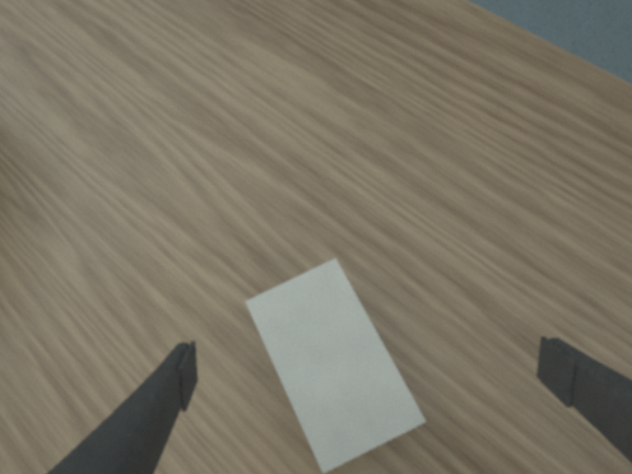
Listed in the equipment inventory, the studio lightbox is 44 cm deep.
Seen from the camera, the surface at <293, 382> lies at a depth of 16.6 cm.
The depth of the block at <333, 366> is 16.8 cm.
